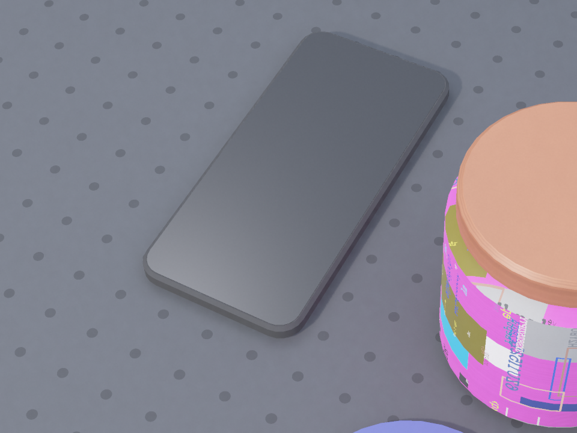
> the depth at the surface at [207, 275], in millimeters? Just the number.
570
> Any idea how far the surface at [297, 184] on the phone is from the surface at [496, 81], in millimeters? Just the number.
111
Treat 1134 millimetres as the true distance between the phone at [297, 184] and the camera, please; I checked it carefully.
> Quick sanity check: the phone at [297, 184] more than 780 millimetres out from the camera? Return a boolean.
true
